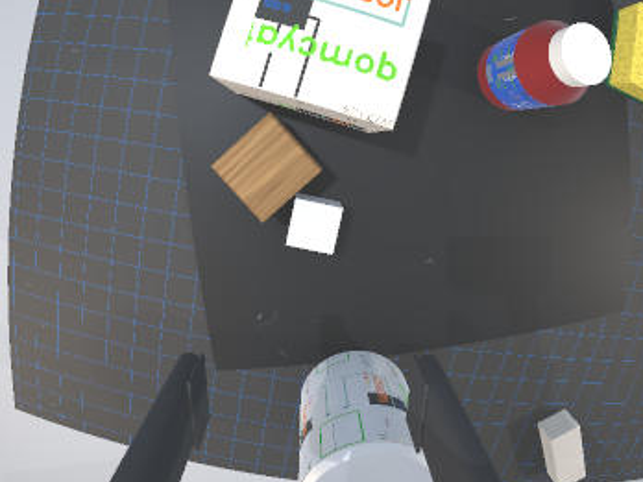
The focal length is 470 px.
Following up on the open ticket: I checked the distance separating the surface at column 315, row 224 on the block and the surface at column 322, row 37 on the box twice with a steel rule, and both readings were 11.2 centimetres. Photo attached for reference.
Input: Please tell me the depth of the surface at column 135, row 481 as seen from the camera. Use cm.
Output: 7.9 centimetres
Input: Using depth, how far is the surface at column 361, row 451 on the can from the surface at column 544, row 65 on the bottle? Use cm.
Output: 21.1 centimetres
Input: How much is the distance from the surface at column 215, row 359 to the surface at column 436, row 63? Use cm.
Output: 25.2 centimetres
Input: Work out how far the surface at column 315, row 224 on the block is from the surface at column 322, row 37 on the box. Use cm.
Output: 11.2 centimetres
